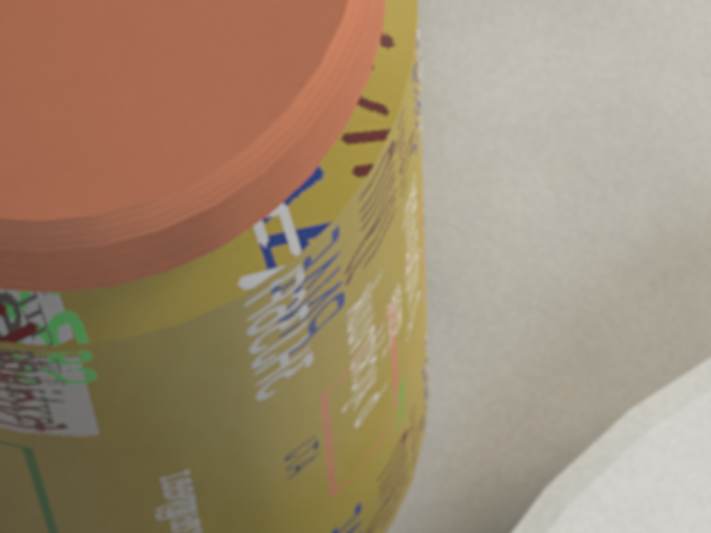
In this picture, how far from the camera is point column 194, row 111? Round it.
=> Approximately 41 cm.
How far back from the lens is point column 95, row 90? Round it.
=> 41 cm, roughly.
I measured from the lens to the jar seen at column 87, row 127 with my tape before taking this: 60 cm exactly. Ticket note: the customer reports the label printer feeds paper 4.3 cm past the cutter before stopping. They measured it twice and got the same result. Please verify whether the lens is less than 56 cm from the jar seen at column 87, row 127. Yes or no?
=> No
